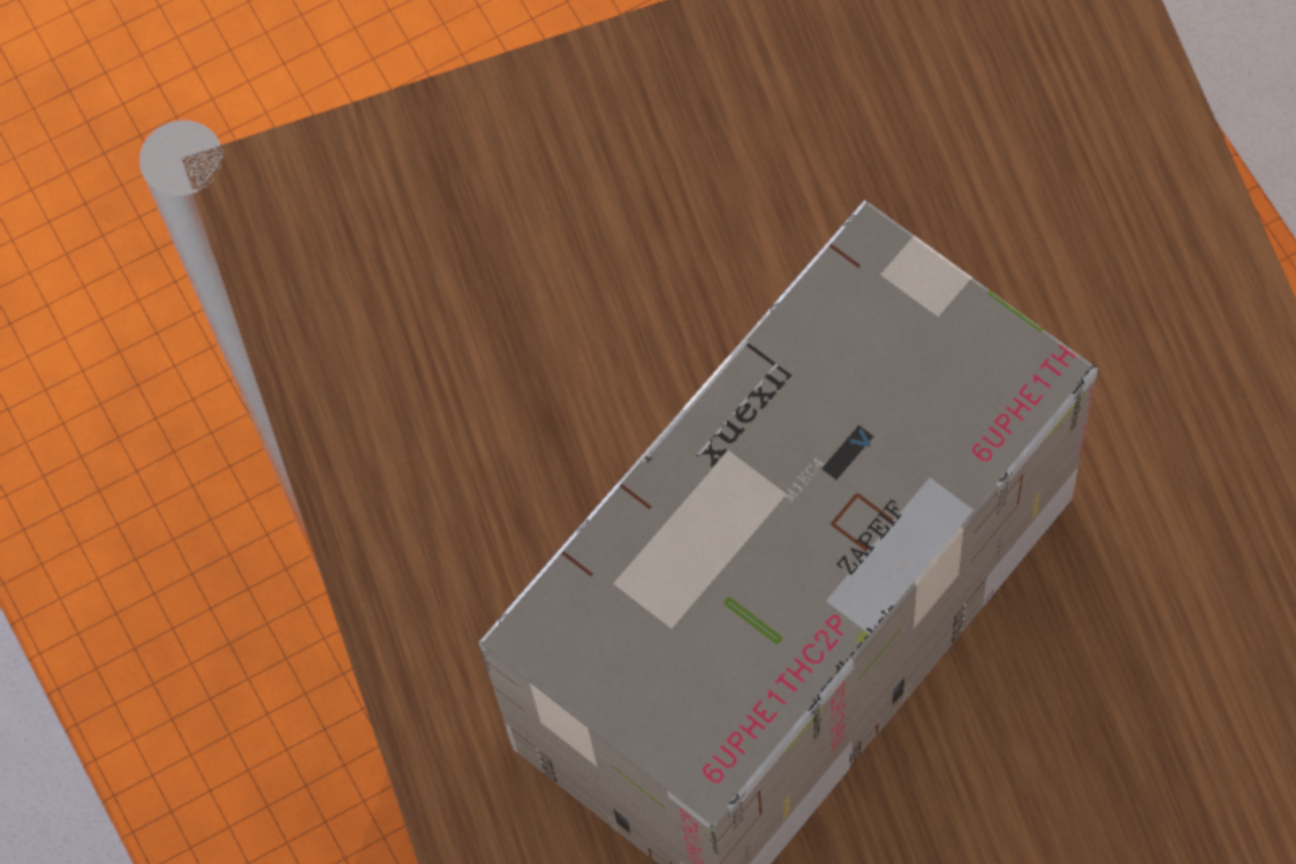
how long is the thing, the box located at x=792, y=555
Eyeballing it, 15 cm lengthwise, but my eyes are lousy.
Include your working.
Depth ≈ 72.1 cm
Endpoints: (583, 802), (1000, 298)
Span in pixels = √((1000 − 583)² + (802 − 298)²) = 654 px
Focal length ≈ 3390 px
Actual span = depth × span in pixels / focal length = 72.1 × 654 / 3390 = 13.9 cm
